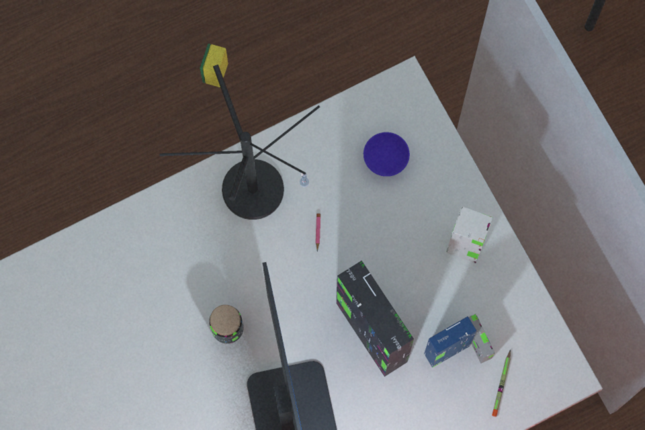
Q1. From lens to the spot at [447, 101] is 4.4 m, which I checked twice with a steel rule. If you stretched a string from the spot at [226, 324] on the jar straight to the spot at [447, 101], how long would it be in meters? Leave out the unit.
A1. 1.3

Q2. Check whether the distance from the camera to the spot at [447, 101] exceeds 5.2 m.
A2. Nope.

